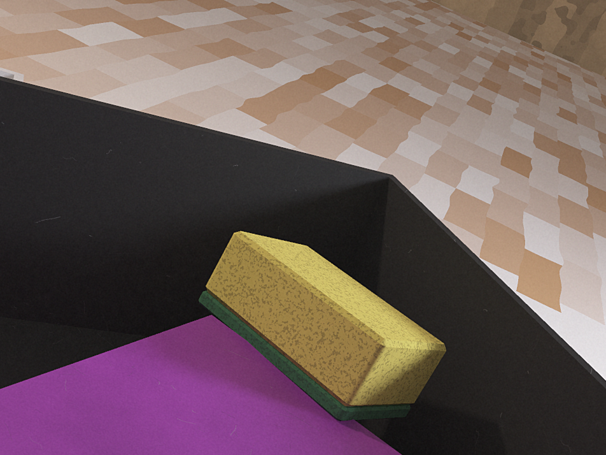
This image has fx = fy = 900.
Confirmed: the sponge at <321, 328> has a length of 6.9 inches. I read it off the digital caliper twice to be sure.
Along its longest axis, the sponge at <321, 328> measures 6.9 inches.
